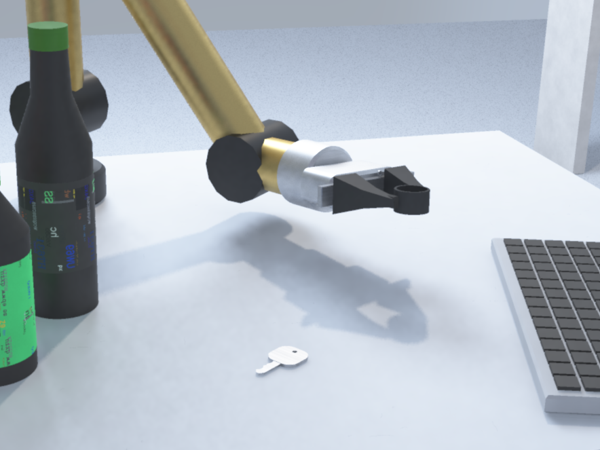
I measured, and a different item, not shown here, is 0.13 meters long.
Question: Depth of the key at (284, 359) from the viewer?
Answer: 0.83 meters

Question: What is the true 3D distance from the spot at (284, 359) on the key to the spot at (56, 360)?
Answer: 0.17 meters

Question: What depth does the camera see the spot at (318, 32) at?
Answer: 5.51 meters

